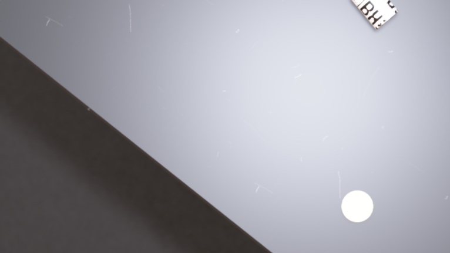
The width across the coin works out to 1 inch.
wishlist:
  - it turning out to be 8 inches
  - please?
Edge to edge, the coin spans 1 inch.
